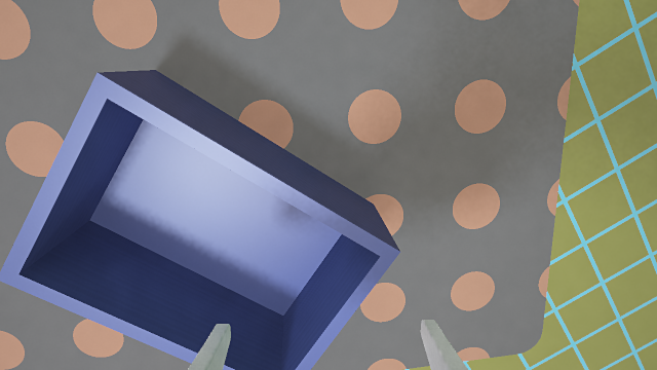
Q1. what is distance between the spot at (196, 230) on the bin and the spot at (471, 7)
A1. about 7in

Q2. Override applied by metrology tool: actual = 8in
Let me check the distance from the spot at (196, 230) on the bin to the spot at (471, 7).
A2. 8in

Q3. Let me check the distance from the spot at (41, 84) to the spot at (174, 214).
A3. about 4in

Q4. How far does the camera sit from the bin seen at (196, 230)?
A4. about 9in

